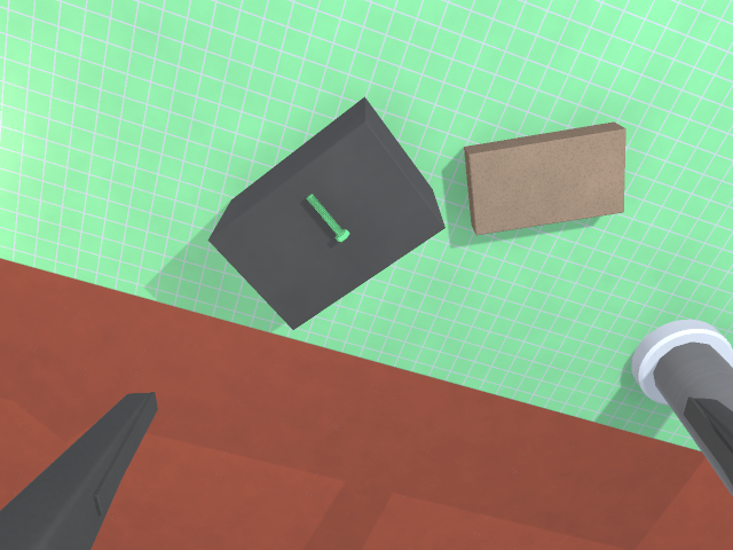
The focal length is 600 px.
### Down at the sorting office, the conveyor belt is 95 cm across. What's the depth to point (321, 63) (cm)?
46.9 cm

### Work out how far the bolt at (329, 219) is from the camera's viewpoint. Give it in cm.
42.4 cm

